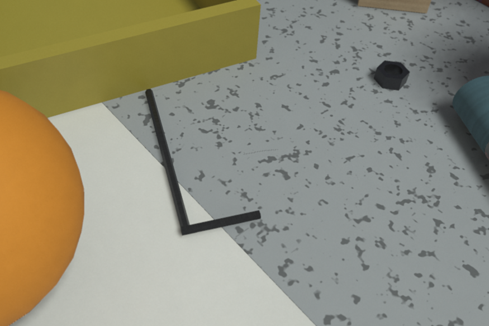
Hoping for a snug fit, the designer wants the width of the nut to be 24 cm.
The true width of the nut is 1.4 cm.
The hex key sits 19.1 cm from the camera.
